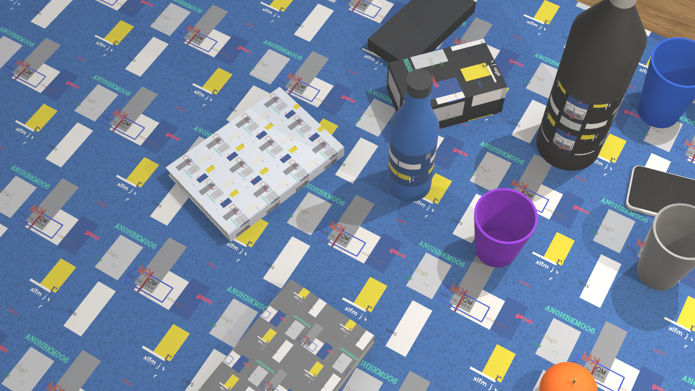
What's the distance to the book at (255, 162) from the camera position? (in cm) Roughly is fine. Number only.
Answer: 122
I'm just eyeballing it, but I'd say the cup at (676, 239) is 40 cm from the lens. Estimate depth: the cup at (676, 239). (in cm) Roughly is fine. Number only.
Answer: 113
